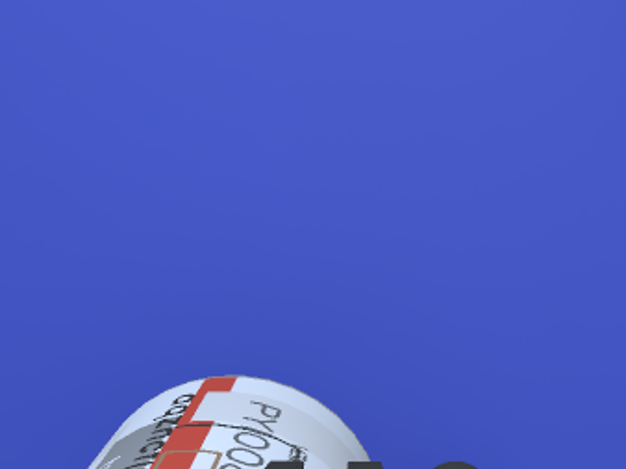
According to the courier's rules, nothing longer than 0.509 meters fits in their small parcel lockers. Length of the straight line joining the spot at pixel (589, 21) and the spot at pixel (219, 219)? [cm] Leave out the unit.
9

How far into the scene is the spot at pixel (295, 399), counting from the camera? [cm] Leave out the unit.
17.2

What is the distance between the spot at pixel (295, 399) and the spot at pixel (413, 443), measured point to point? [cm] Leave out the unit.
3.1

